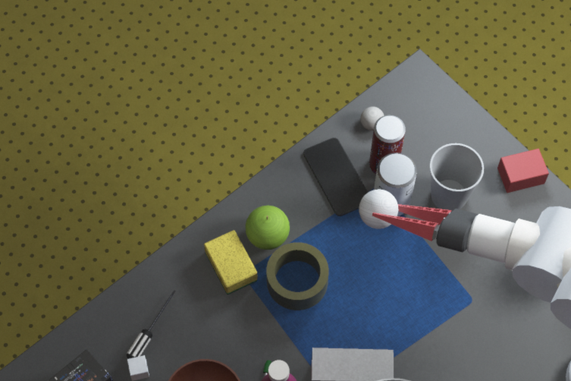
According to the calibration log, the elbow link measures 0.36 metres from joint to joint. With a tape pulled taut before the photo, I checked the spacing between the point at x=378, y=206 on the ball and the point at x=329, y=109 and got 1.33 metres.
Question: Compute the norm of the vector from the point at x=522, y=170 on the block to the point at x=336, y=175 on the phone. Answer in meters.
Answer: 0.32 metres

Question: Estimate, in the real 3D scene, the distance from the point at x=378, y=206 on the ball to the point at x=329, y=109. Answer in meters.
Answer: 1.33 metres

